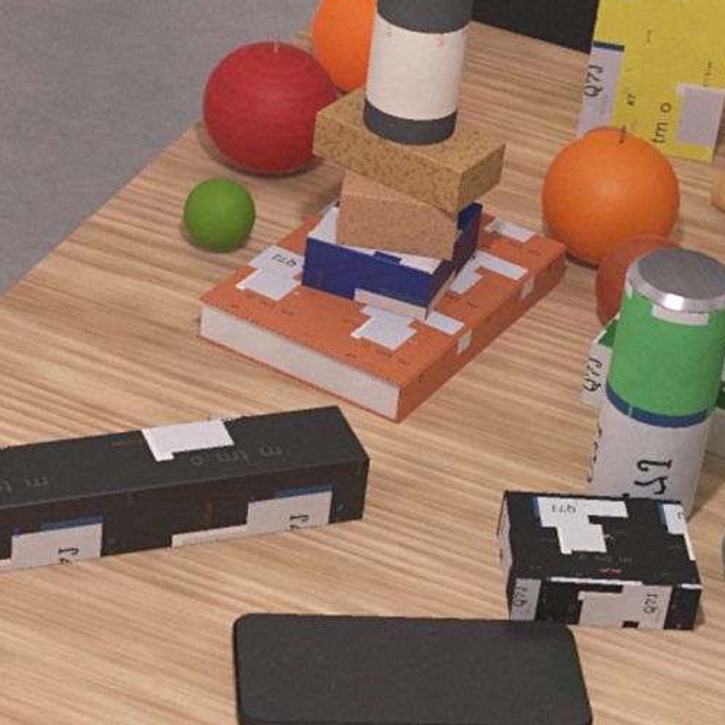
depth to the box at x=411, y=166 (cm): 125
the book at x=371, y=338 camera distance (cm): 125.6
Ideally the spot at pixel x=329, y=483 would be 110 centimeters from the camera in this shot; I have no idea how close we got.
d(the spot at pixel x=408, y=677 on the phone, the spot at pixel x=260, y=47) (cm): 47.9
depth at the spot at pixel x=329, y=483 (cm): 114.6
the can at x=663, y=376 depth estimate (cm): 112.8
